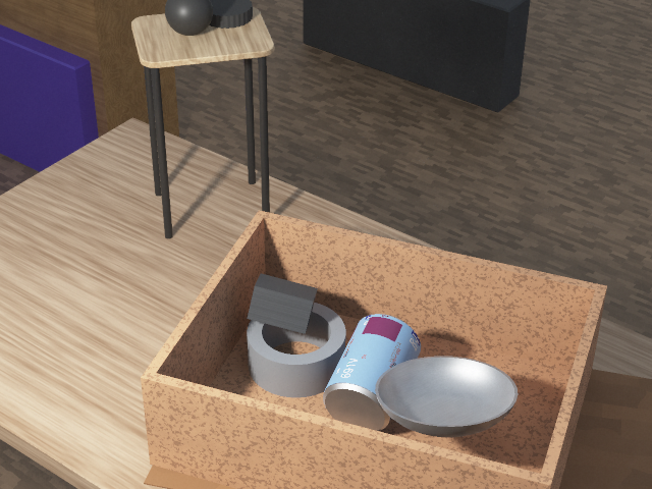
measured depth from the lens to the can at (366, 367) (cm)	127
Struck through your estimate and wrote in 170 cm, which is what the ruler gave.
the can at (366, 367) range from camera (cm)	170
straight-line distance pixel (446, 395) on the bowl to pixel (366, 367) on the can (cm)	12
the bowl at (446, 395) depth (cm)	171
